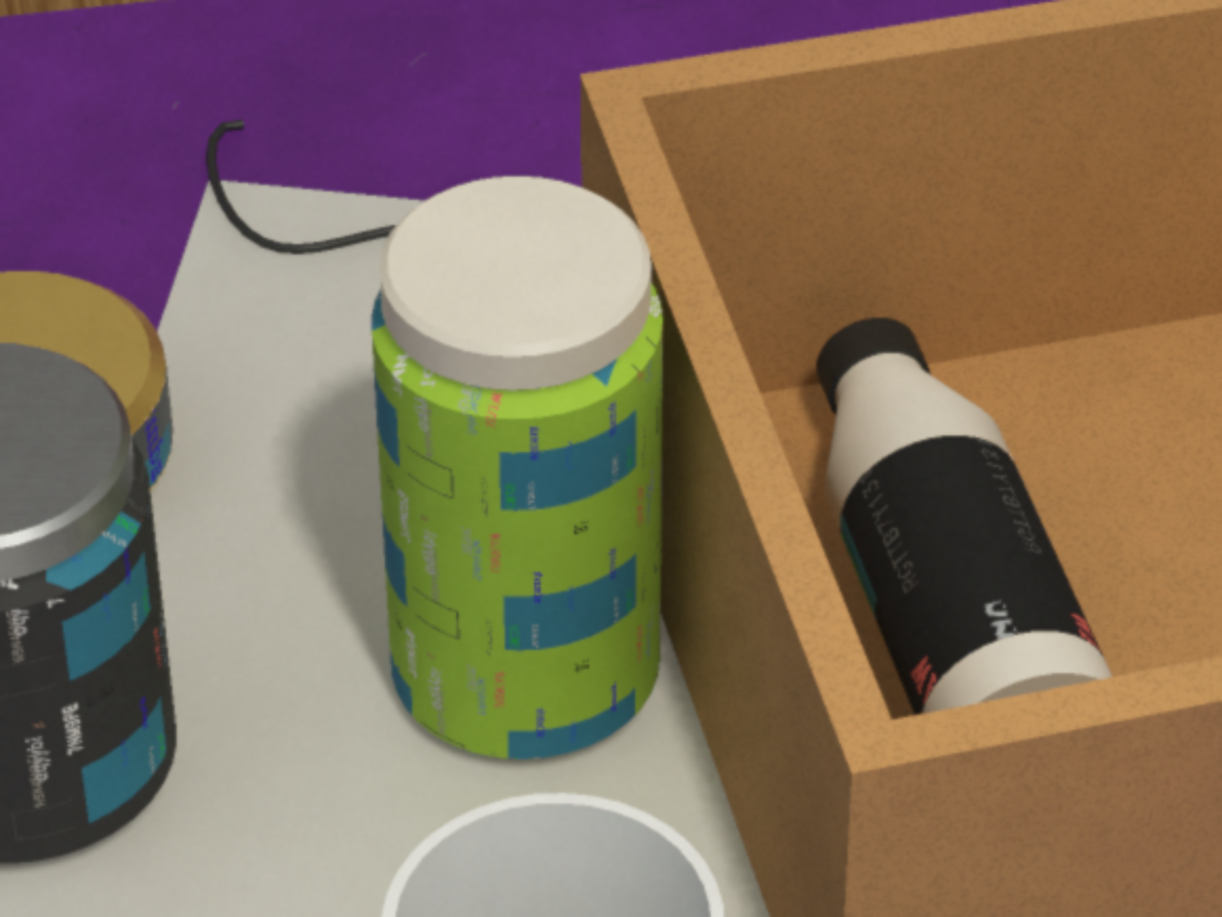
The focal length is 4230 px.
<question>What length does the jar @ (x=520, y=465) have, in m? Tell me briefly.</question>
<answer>The span of the jar @ (x=520, y=465) along its longest direction is 0.158 m.</answer>
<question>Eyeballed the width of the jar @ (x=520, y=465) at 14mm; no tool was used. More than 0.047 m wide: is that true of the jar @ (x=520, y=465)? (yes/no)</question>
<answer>Yes.</answer>
